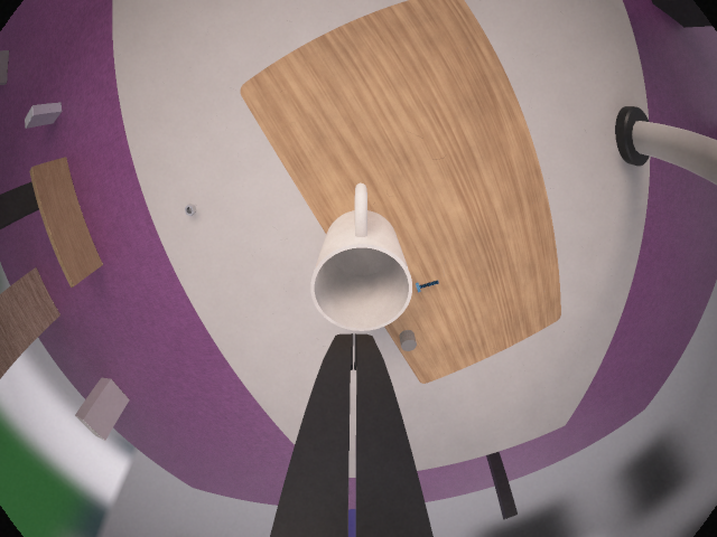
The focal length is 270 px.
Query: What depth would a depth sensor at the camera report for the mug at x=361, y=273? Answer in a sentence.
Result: The mug at x=361, y=273 sits about 31.1 centimeters away.
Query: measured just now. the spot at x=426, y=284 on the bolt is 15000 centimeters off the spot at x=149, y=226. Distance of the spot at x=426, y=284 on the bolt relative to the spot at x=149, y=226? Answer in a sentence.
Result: I think there's been a mix-up: it looks like 127.6 centimeters, not 15000 centimeters.
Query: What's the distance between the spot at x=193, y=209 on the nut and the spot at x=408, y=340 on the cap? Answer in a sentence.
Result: I get 31.6 centimeters.
